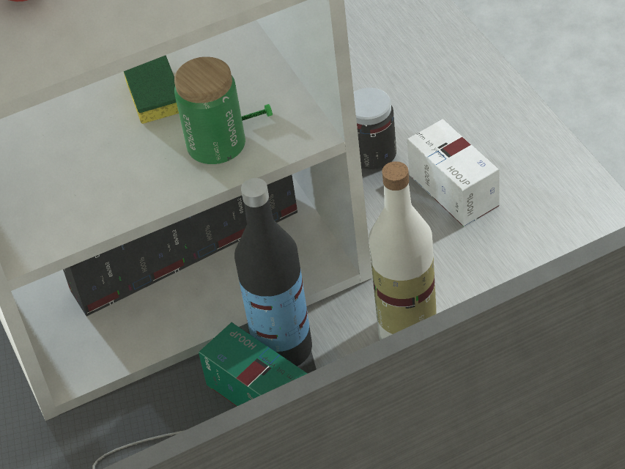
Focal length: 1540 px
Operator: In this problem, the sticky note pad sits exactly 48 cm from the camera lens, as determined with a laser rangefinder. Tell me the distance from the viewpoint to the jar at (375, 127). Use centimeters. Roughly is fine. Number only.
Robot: 211
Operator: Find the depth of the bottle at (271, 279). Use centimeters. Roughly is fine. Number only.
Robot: 182
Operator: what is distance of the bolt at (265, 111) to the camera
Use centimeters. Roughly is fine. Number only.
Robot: 187
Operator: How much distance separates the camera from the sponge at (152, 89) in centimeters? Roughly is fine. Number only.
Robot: 189
